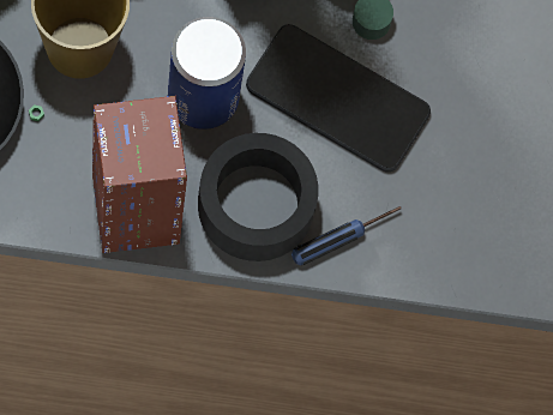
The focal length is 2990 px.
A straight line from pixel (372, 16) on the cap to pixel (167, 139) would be 0.31 meters long.
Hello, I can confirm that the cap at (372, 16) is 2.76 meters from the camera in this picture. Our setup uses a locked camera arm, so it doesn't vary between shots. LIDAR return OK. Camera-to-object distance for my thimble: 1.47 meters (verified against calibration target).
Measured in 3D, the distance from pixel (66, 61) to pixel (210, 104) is 0.14 meters.
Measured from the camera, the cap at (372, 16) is 2.76 meters away.
